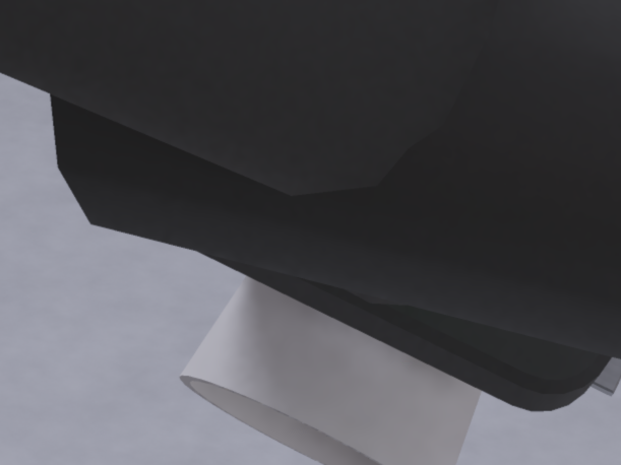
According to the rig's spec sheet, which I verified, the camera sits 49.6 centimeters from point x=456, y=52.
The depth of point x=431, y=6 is 48.3 centimeters.
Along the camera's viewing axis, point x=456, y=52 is 49.6 centimeters out.
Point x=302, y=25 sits 46.3 centimeters from the camera.
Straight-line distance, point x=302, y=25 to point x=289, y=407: 35.8 centimeters.
